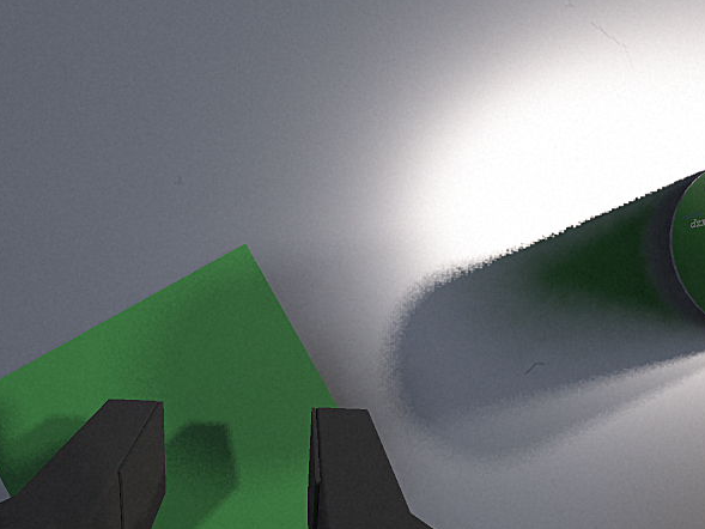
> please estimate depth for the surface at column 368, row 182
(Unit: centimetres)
14.7cm
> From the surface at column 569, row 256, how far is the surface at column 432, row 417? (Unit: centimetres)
6.3cm
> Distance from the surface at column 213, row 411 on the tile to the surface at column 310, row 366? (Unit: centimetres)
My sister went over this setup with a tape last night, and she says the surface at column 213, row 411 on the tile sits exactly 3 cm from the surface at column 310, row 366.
3cm
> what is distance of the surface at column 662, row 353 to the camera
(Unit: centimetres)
15.7cm
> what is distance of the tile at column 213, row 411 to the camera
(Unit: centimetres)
13.2cm
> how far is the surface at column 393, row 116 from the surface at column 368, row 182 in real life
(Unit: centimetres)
2.2cm
